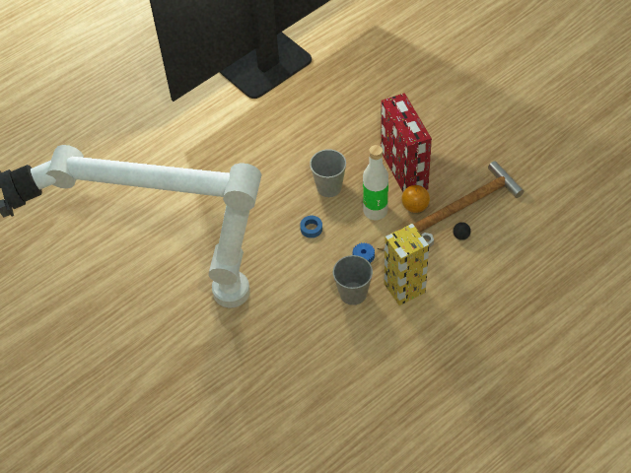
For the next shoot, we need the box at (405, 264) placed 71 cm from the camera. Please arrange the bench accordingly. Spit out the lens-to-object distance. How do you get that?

Real span ≈ 9.6 cm
Opposite edges: (385, 264), (427, 264)
Span in the image = 427 - 385 = 42 px
Focal length ≈ 1100 px
Distance from the camera = focal length * real span / span in the image = 1100 * 9.6 / 42 = 251.4 cm
